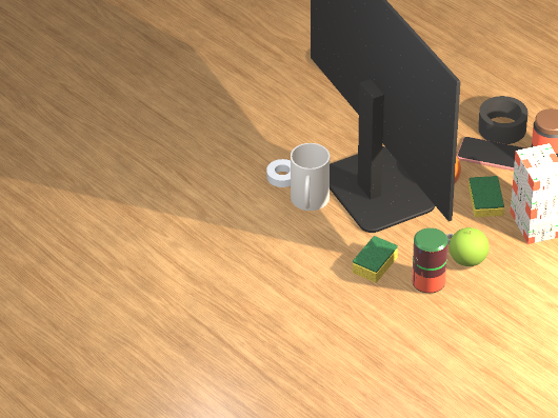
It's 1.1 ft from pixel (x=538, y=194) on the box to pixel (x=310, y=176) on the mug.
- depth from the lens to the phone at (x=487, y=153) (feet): 10.7
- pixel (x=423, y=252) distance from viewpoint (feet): 9.8
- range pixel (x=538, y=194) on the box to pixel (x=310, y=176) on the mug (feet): 1.1
